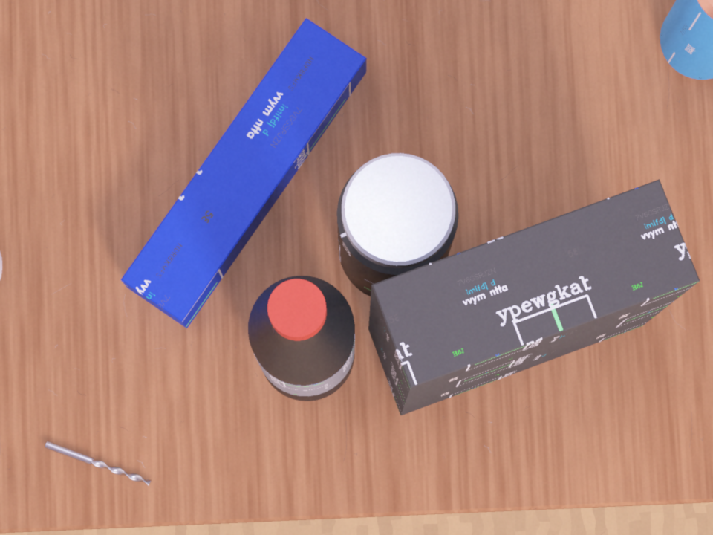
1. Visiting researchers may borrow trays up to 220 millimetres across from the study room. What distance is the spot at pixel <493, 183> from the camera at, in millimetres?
1250 millimetres
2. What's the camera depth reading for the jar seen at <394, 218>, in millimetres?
1098 millimetres
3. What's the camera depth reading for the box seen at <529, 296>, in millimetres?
1030 millimetres
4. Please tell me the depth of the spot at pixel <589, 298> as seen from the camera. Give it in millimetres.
1030 millimetres
